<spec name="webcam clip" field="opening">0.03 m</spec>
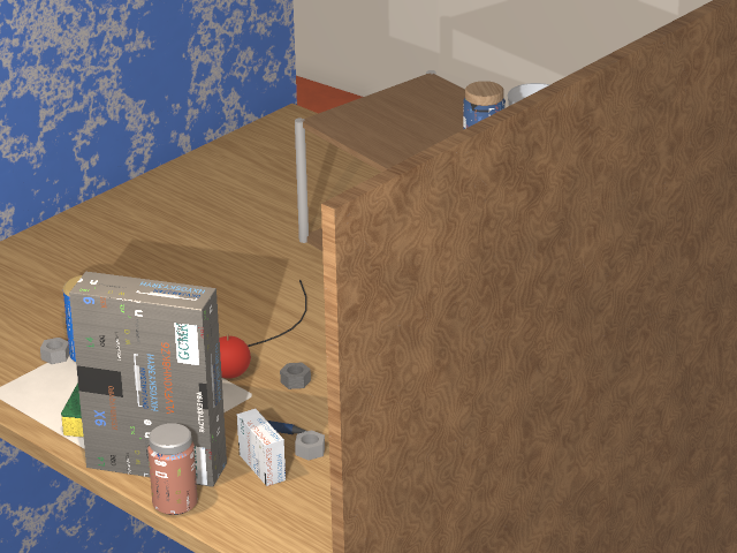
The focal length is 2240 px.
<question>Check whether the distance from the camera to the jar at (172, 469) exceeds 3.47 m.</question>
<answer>No.</answer>
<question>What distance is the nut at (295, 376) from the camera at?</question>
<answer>3.23 m.</answer>
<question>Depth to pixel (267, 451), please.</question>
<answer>3.01 m.</answer>
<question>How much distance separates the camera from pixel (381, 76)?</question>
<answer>6.18 m.</answer>
